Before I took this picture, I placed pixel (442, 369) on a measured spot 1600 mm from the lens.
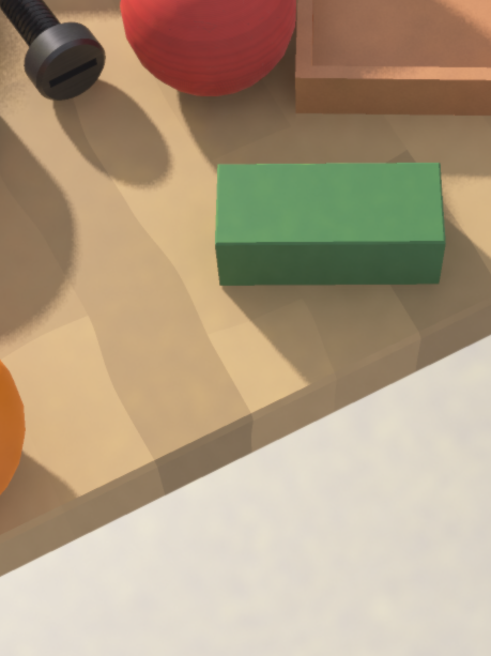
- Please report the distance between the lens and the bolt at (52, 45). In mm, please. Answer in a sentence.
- The depth is 604 mm.
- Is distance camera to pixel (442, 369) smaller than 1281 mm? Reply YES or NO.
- NO.
